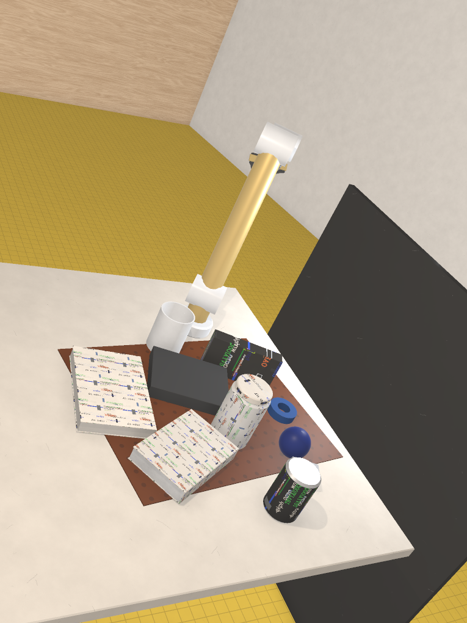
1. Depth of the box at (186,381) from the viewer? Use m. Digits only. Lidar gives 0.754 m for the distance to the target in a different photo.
1.443
